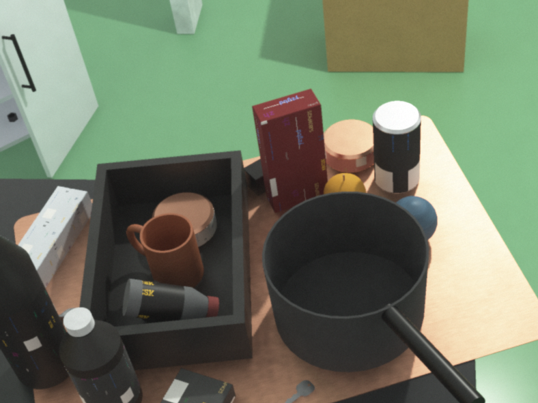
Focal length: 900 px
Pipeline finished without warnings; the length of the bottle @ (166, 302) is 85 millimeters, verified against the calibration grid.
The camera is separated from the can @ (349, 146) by 977 millimeters.
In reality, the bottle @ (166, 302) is 33 millimeters wide.
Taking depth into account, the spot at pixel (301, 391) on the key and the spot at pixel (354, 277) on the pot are 138 millimeters apart.
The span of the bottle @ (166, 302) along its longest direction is 85 millimeters.
